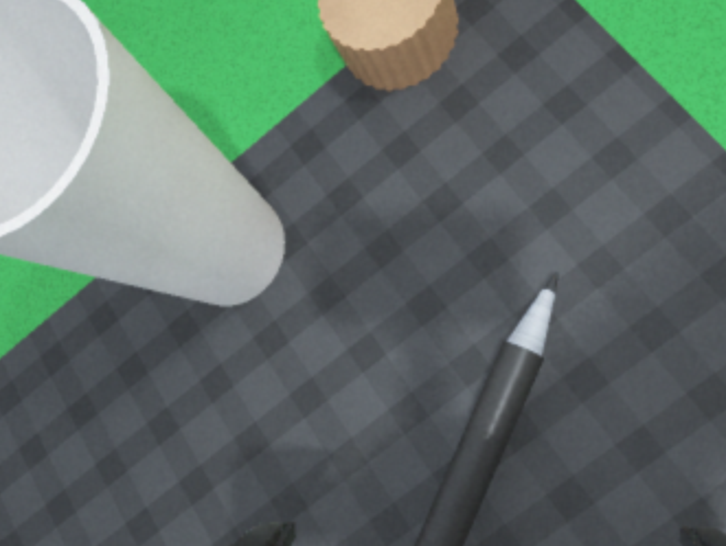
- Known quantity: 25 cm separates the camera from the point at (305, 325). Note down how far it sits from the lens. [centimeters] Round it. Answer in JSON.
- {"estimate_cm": 25}
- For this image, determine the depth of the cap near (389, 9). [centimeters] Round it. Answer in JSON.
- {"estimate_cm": 25}
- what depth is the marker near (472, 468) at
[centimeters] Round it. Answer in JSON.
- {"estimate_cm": 19}
